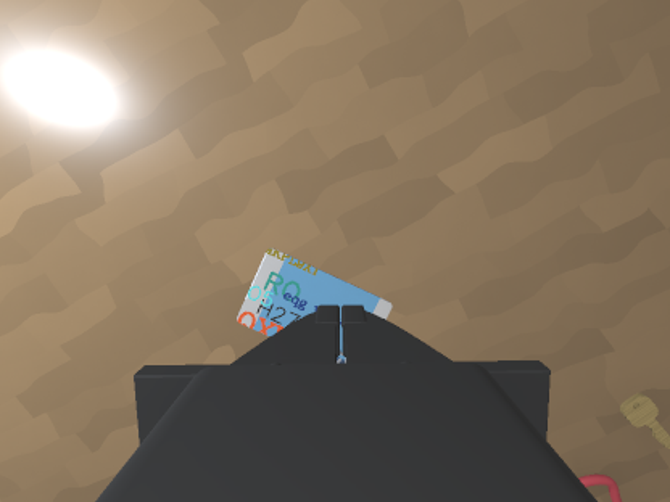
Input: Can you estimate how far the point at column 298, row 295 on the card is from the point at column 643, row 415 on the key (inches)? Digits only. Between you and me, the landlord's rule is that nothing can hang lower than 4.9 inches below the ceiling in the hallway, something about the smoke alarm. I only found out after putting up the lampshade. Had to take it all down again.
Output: 9.2
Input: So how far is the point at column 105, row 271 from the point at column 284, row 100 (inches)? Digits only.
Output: 6.1
